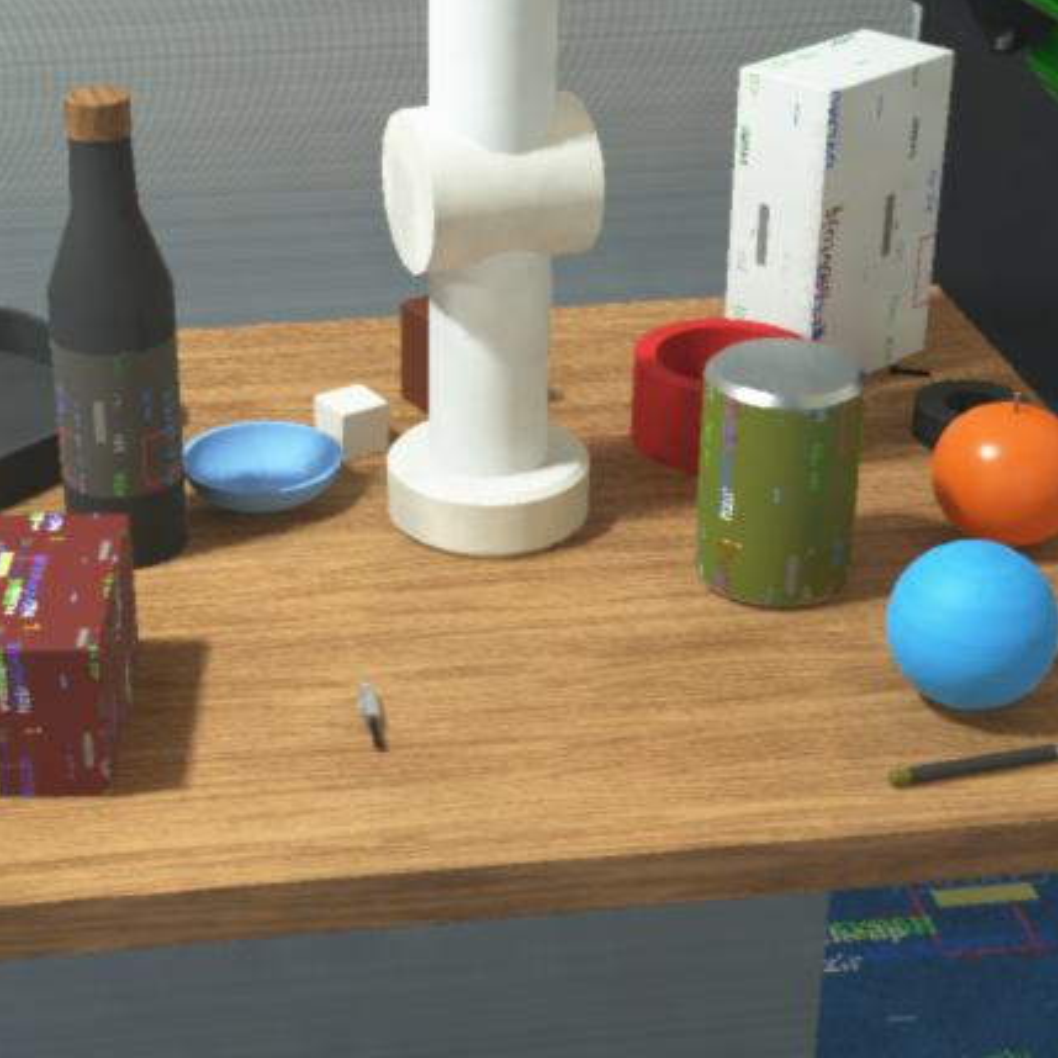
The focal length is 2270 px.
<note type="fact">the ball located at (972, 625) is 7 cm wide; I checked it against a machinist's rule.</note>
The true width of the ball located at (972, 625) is 7 cm.
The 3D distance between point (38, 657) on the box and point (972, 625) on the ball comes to 38 cm.
